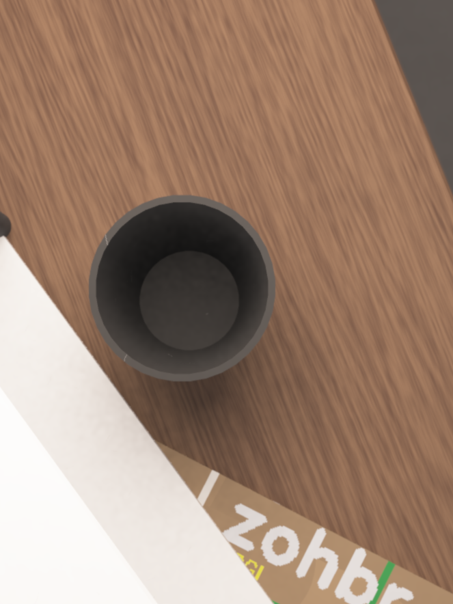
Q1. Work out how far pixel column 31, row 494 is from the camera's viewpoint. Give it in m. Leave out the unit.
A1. 0.319

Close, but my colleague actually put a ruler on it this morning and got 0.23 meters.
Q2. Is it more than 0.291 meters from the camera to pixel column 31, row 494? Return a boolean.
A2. false

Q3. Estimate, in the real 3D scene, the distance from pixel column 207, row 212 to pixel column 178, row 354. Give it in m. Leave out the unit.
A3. 0.062

